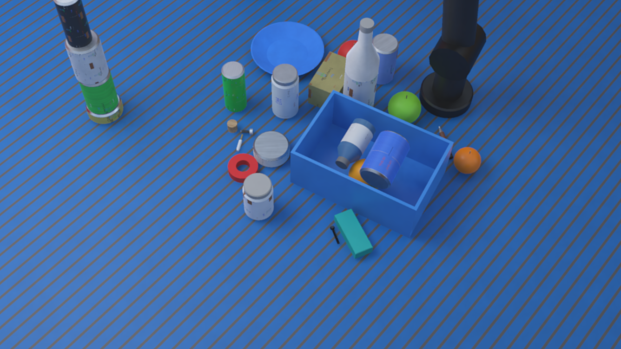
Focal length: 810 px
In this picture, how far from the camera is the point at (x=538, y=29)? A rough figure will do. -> 7 feet
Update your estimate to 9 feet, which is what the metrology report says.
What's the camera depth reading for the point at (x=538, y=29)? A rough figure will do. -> 9 feet
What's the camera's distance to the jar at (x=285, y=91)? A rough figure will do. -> 8 feet
